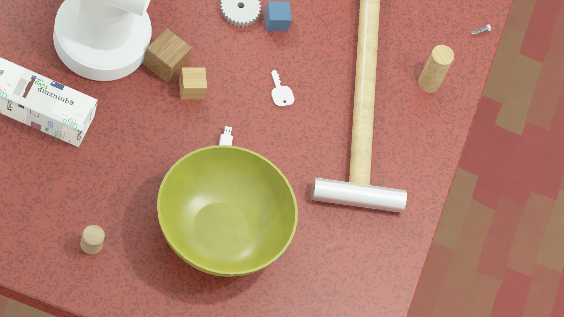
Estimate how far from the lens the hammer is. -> 2.41 m
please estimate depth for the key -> 2.44 m
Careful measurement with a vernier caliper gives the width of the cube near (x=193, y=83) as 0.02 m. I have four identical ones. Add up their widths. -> 0.08 m
